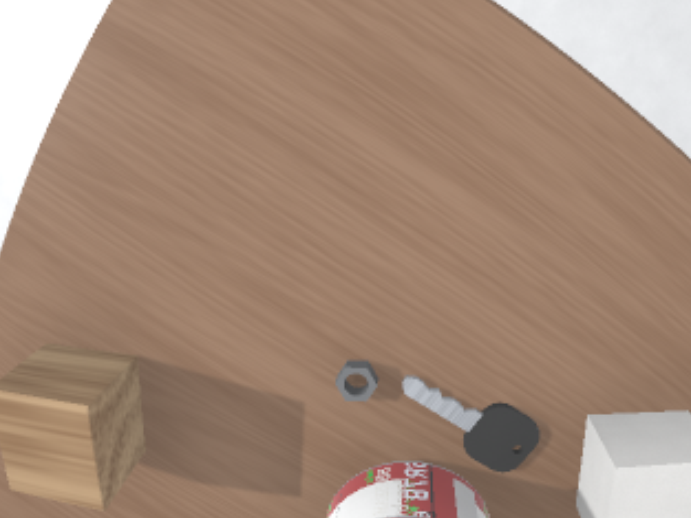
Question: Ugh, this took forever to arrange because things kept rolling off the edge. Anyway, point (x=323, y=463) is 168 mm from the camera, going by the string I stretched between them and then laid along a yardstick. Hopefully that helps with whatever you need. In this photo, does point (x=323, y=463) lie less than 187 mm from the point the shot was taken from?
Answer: yes

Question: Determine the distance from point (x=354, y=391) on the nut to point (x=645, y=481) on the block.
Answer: 80 mm

